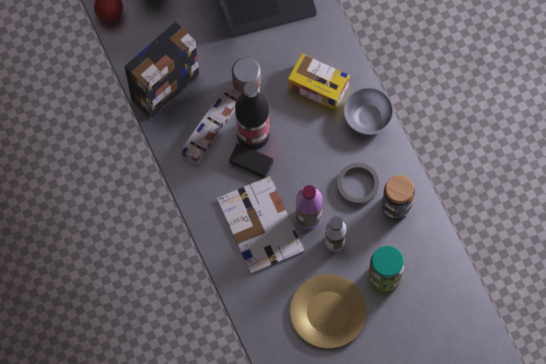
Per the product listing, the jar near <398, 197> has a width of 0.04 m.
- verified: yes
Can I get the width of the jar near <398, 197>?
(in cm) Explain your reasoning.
Actual span = 4.0 cm (given)
There's nothing to calculate: the width is 4.0 cm.
